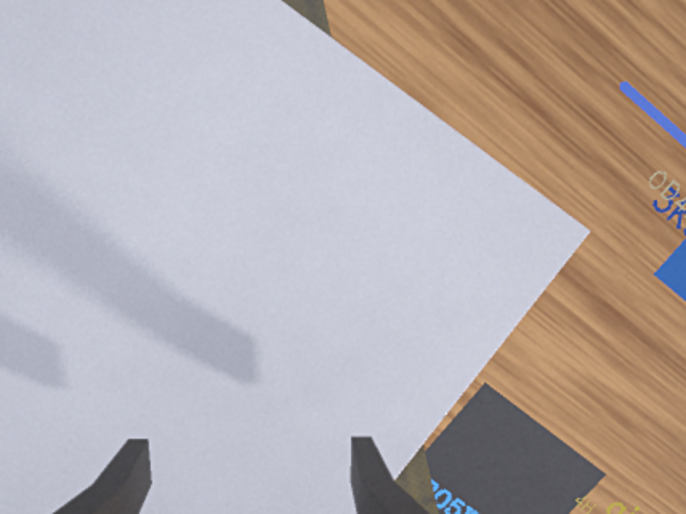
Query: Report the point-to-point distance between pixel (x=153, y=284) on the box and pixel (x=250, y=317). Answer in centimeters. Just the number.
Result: 2.8
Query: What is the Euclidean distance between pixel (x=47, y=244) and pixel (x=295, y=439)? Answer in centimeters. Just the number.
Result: 8.8
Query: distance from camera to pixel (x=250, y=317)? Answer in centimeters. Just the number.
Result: 13
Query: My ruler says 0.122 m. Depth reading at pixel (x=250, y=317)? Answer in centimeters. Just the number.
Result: 12.2
